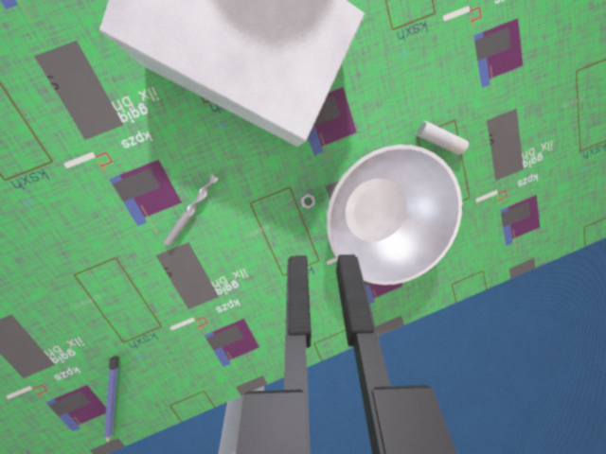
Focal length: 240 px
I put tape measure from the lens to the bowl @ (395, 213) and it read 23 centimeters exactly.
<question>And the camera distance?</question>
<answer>23 centimeters</answer>
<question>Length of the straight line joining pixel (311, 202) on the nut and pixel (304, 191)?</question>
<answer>1.2 centimeters</answer>
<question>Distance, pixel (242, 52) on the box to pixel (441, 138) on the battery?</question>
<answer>17 centimeters</answer>
